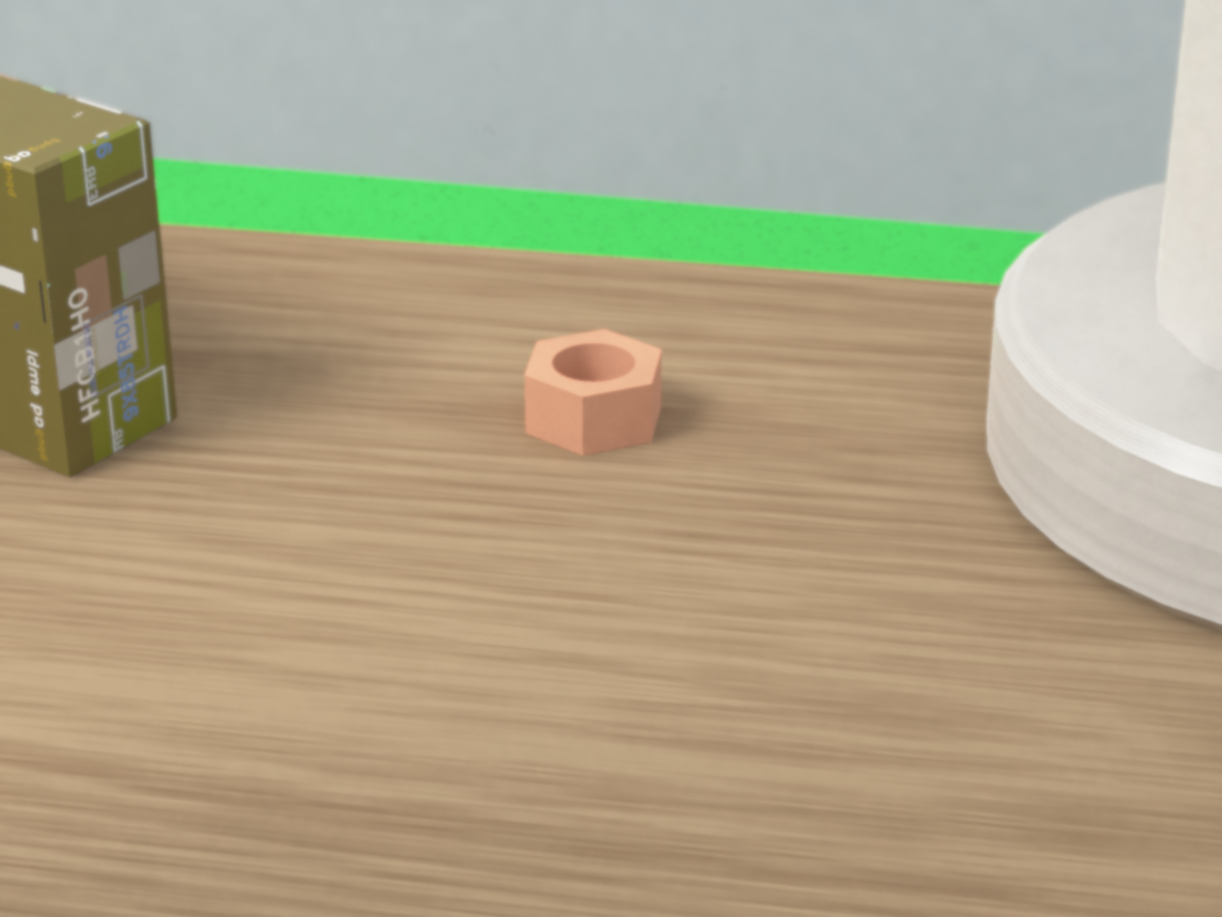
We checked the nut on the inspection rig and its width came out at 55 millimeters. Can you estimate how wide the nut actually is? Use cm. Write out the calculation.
Real size = 5.5 cm (as stated)
No estimate is needed, so the answer is 5.5 cm.
